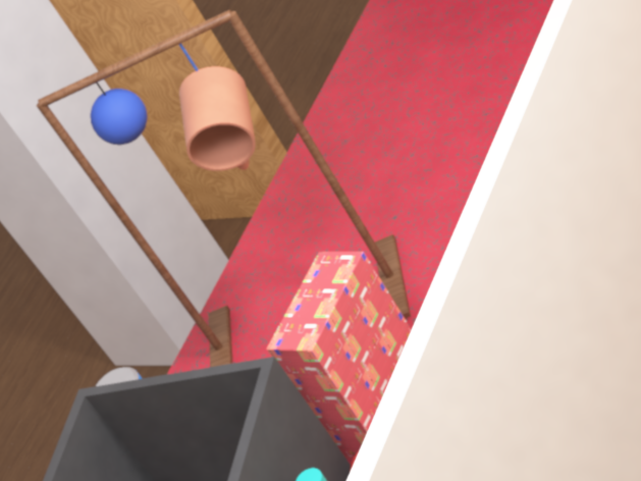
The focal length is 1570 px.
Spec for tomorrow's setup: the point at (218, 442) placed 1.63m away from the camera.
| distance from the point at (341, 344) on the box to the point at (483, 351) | 0.33m. |
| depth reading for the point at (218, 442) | 1.82m. |
